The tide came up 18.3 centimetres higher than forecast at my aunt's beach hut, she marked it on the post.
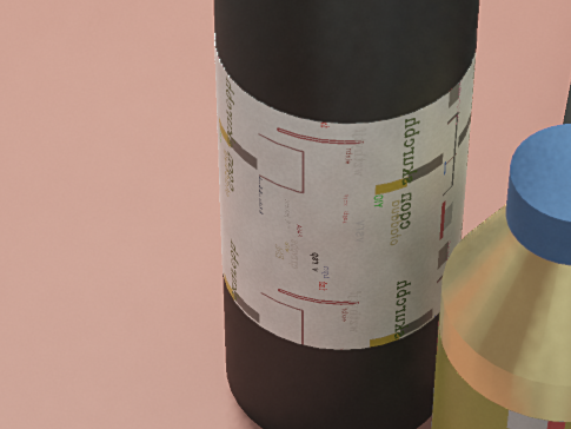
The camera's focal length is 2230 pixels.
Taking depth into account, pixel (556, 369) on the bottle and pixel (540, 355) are 0.4 centimetres apart.
